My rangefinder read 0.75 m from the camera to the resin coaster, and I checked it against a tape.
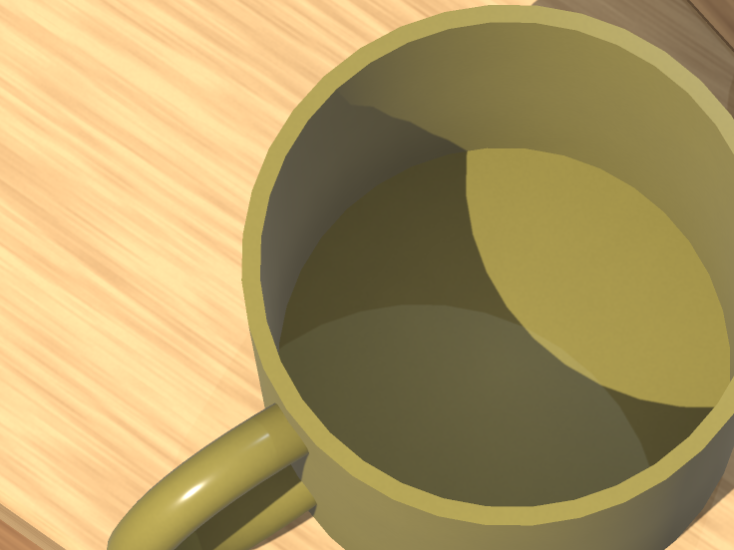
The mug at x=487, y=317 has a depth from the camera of 0.73 m.
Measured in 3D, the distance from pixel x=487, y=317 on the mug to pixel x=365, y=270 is 0.02 m.
